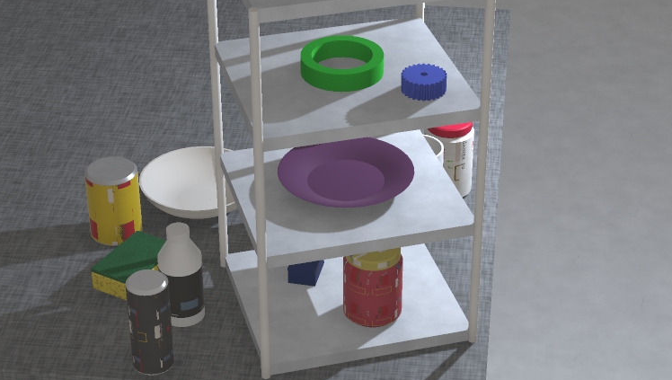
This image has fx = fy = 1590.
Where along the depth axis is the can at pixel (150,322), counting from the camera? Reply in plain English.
That's 1.98 m.
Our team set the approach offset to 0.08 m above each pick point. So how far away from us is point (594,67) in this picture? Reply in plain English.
About 4.25 m.
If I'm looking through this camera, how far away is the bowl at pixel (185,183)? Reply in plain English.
Approximately 2.4 m.
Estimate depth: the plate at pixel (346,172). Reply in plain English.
2.08 m, roughly.
